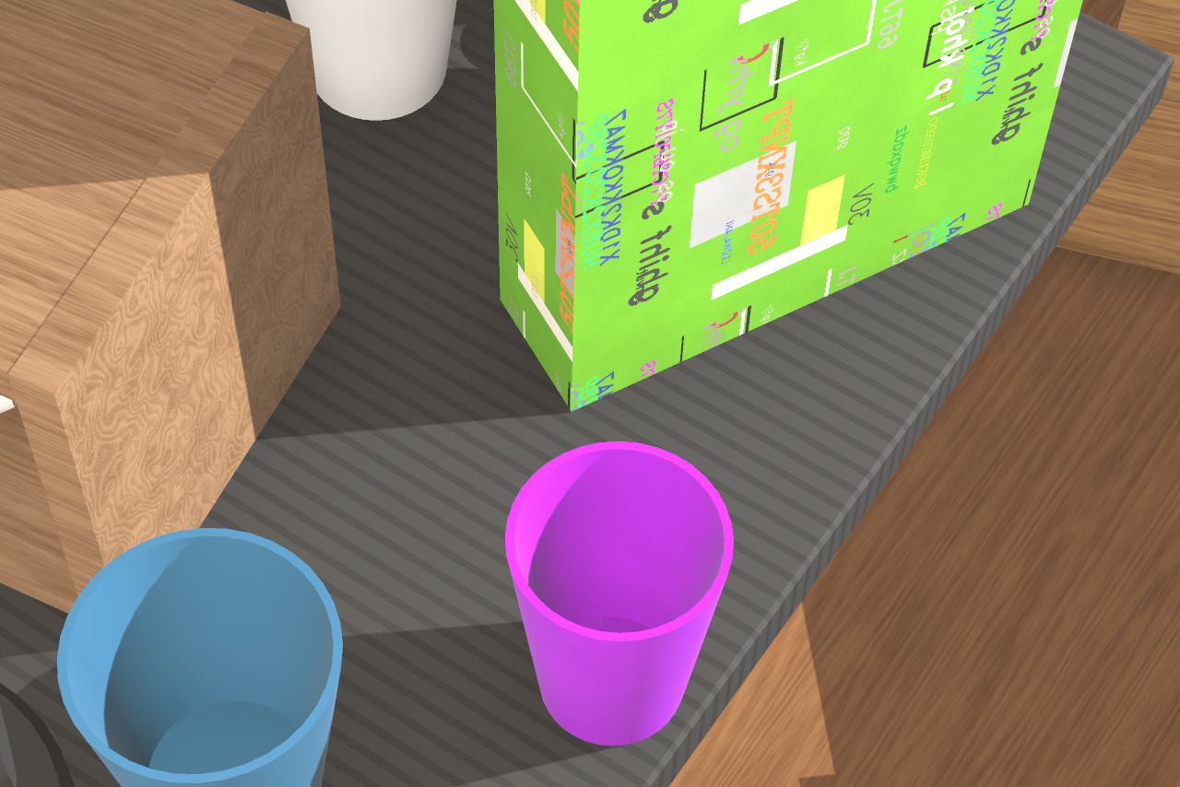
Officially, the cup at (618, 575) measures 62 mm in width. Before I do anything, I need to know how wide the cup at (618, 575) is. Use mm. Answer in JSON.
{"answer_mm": 62}
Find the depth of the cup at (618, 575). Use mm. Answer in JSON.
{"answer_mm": 823}
